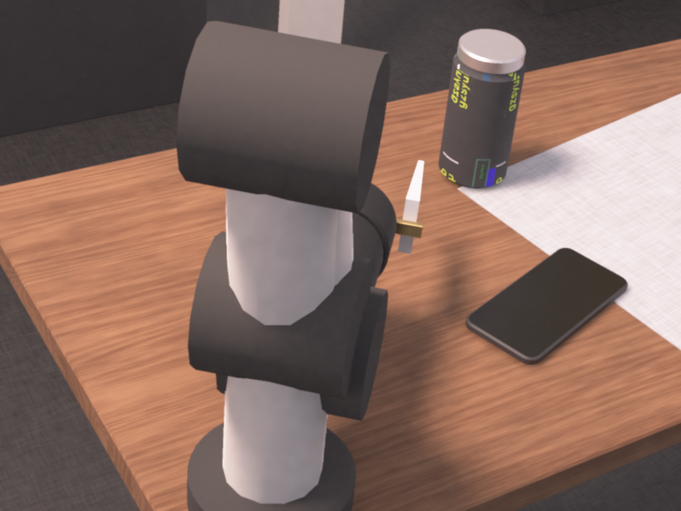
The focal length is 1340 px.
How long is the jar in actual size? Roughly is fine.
15 cm

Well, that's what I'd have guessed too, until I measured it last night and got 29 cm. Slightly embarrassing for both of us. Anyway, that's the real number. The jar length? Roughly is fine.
29 cm

